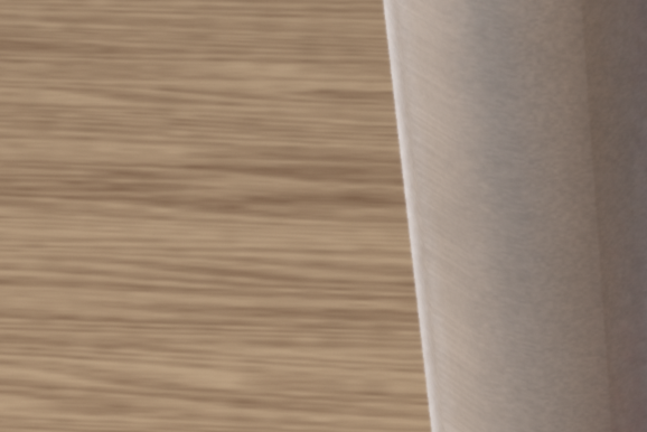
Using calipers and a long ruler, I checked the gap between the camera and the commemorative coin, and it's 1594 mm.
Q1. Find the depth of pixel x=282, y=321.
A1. 2125 mm

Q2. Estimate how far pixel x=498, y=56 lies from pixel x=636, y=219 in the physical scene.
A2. 39 mm

